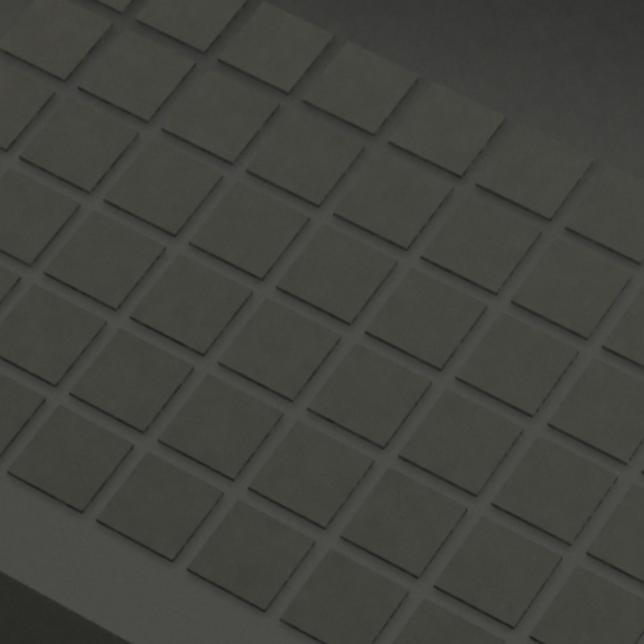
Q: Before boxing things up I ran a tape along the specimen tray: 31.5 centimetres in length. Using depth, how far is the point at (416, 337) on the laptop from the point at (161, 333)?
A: 4.6 centimetres
